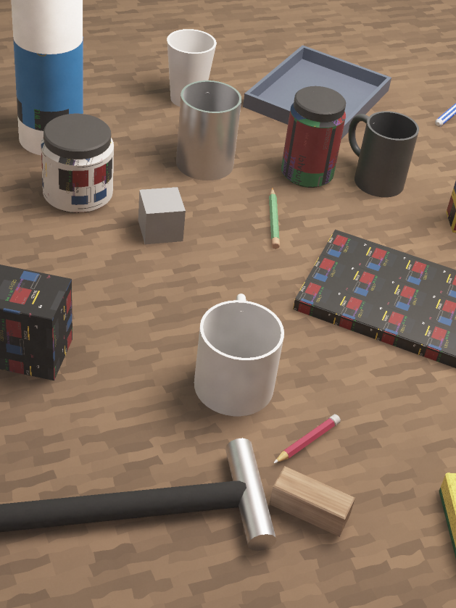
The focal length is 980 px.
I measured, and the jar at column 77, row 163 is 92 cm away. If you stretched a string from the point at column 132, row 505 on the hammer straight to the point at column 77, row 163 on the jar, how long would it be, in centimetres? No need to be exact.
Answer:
About 36 cm
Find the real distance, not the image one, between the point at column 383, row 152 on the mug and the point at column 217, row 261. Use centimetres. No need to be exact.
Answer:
About 21 cm
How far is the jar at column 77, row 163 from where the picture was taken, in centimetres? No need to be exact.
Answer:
92 cm
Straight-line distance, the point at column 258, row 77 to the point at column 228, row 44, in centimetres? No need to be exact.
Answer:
About 9 cm
